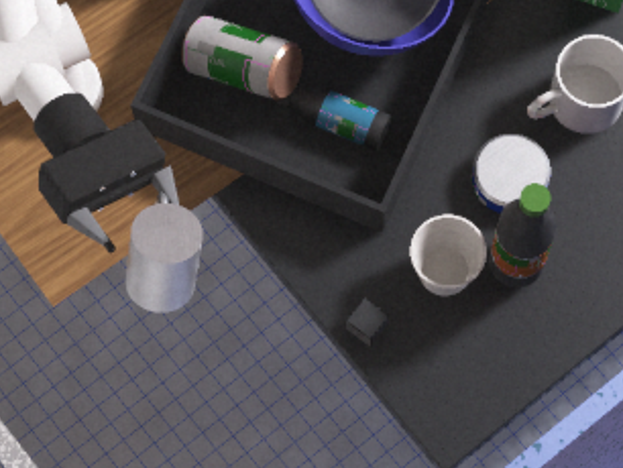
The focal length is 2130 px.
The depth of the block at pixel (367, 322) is 2.27 metres.
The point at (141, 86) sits 2.31 metres from the camera.
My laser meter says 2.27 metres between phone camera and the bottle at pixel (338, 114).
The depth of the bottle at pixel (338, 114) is 2.27 metres.
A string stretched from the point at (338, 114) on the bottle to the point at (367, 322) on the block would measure 0.23 metres.
